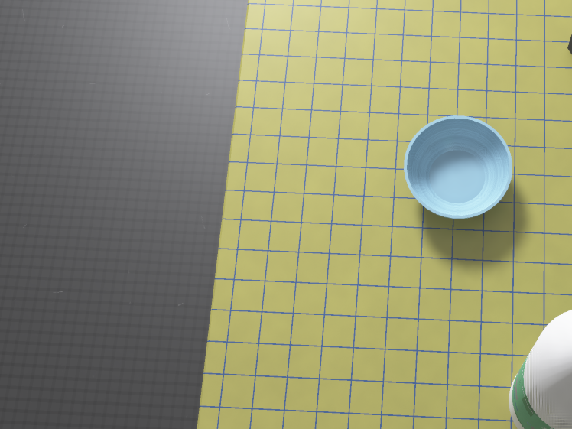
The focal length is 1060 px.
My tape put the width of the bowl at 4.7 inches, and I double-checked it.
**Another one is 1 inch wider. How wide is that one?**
5.7 inches

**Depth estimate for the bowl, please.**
47.5 inches

